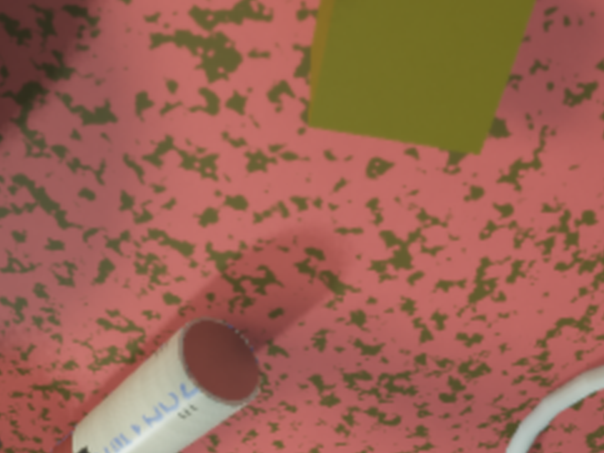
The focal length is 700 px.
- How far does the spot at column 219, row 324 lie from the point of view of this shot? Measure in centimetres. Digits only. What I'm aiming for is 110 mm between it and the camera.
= 14.9
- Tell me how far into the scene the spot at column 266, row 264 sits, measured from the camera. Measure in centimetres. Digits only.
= 13.9
